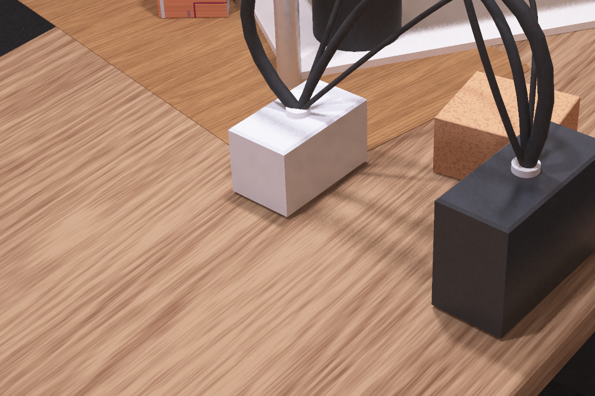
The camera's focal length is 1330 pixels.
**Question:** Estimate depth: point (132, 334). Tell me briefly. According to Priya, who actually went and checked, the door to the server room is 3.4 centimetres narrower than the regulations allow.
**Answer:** Estimated at 88.1 centimetres.

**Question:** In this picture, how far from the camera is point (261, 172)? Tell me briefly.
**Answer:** 97.1 centimetres or so.

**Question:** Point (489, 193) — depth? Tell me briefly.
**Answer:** Around 84.1 centimetres.

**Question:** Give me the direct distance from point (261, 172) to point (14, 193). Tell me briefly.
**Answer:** ~19.6 centimetres

